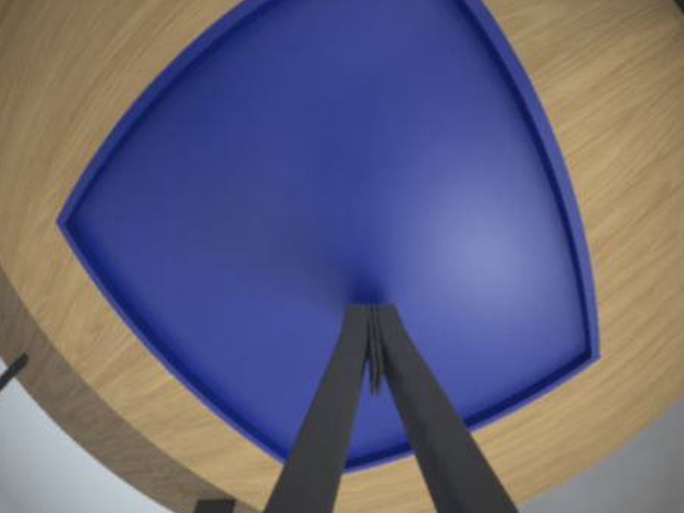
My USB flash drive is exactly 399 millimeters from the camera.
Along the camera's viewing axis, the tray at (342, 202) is 111 millimeters out.
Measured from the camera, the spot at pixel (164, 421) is 185 millimeters away.
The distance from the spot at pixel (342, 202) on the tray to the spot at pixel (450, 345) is 85 millimeters.
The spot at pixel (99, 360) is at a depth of 165 millimeters.
